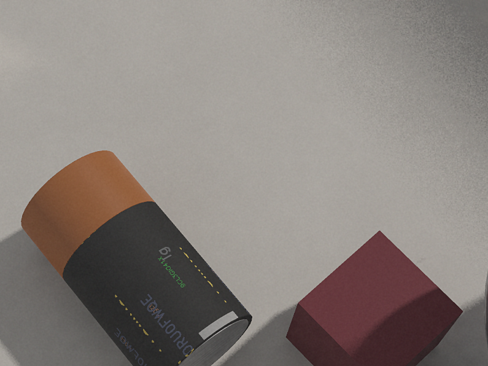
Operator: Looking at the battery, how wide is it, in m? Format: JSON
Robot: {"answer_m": 0.032}
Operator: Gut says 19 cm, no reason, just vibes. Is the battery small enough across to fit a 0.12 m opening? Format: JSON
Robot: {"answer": true}
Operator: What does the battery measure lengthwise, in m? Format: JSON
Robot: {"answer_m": 0.067}
